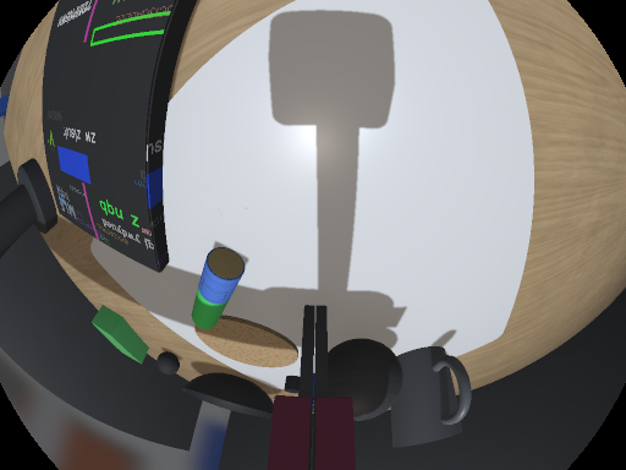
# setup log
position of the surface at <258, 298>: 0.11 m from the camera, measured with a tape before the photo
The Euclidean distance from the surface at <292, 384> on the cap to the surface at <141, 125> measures 0.23 m.
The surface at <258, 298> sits 0.11 m from the camera.
